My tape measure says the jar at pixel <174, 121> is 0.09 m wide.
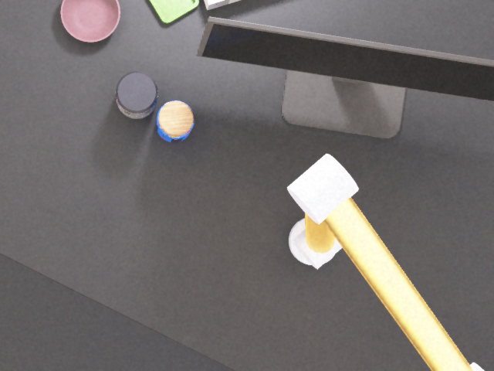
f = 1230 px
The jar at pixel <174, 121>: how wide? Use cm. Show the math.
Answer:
Actual size ~ 9.0 cm (as stated)
No estimate is needed, so the answer is 9.0 cm.
